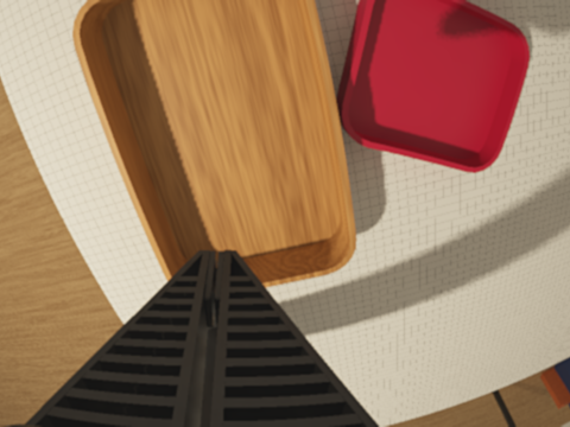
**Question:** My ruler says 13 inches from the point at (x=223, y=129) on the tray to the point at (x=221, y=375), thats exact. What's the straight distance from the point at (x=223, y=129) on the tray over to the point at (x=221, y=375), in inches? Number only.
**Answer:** 13

